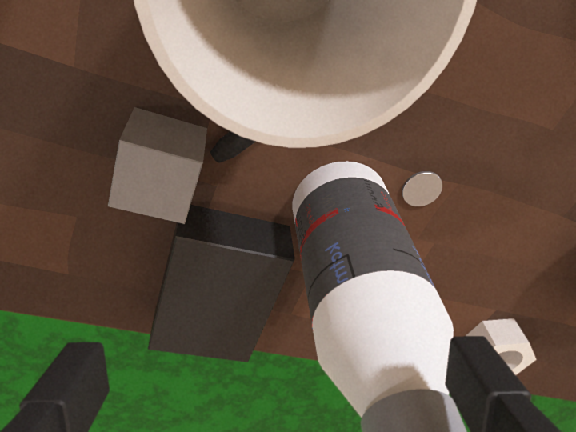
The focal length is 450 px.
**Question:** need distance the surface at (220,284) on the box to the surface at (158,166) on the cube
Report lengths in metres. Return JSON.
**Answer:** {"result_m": 0.073}

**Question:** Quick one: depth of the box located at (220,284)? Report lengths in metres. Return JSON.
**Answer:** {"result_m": 0.223}

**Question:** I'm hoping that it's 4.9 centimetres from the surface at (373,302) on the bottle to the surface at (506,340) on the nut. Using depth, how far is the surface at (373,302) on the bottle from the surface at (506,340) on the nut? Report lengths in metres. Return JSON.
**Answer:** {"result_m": 0.191}

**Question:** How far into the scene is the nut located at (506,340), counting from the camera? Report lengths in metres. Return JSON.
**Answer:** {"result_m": 0.291}

